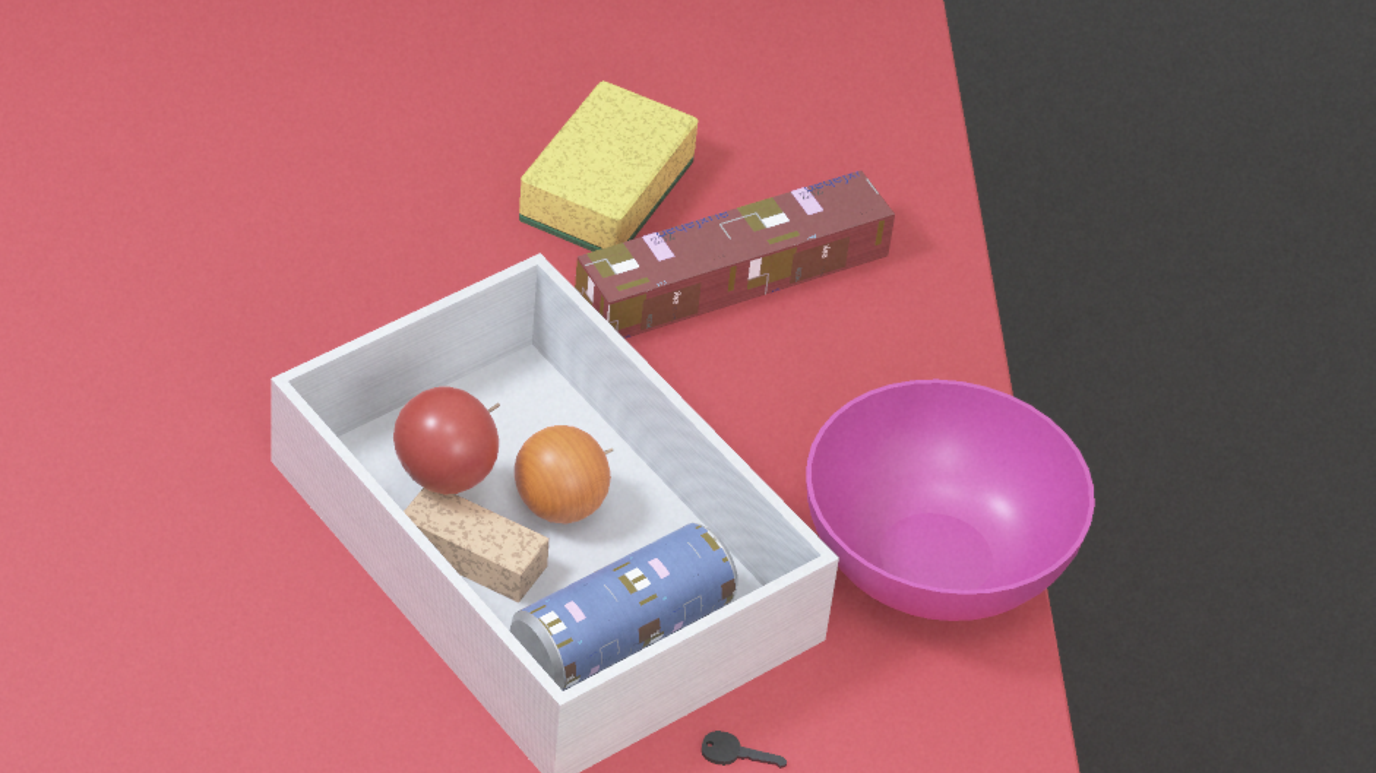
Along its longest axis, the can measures 0.14 m.
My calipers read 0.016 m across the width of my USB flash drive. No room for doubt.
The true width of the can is 0.05 m.
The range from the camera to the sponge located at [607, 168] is 2.44 m.
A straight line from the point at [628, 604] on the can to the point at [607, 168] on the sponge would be 0.38 m long.
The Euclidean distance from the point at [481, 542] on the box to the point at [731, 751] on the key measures 0.2 m.
